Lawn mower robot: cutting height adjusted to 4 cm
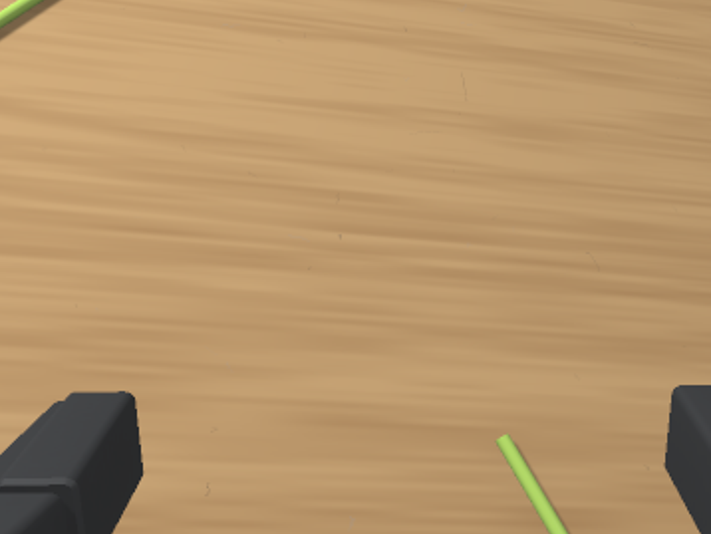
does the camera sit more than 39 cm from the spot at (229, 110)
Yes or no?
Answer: No.
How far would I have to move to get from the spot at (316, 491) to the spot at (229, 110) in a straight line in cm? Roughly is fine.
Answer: 11 cm.
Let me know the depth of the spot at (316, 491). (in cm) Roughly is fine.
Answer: 19 cm.
